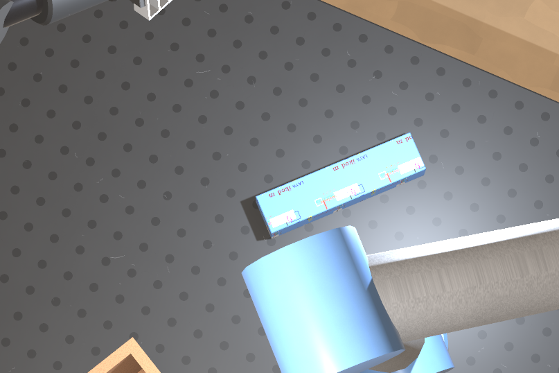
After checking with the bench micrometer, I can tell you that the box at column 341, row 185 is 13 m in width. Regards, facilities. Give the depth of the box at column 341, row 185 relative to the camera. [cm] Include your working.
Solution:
13 m can't be right, so I'll go by the picture.
Actual size ≈ 4.8 cm
Edge pixels: (332, 164), (349, 206)
Apparent size = sqrt((349 - 332)^2 + (206 - 164)^2) = 45 px
Focal length ≈ 2000 px
Depth = focal length * actual size / apparent size = 2000 * 4.8 / 45 = 213.3 cm
